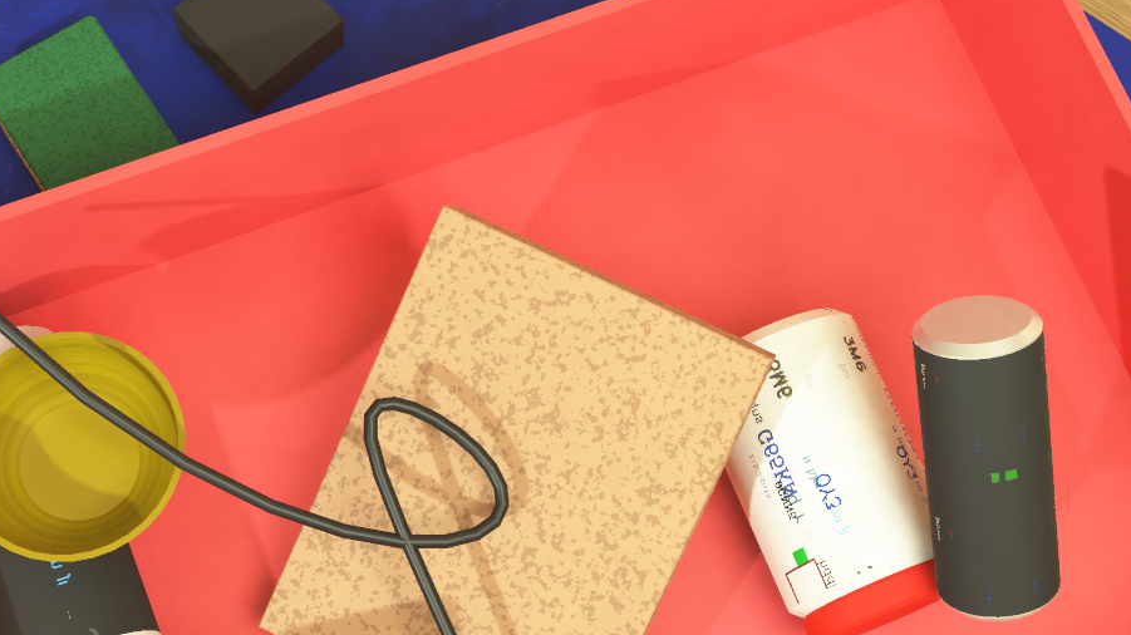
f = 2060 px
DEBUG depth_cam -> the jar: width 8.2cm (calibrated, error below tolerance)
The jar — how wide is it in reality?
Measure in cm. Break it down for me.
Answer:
True size = 8.2 cm, as given
Answer: 8.2 cm
